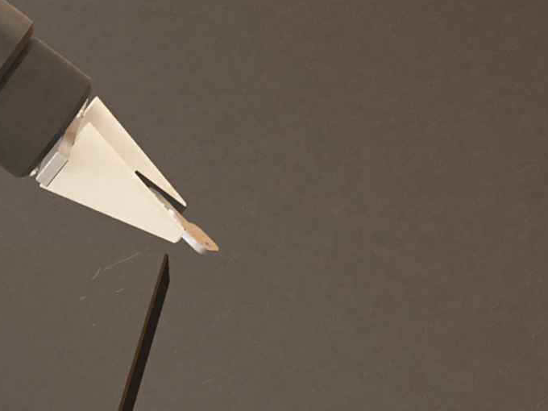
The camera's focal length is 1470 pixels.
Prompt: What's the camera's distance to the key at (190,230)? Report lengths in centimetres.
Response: About 66.8 centimetres.

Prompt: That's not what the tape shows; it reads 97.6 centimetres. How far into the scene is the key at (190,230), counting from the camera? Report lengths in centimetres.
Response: 97.6 centimetres.

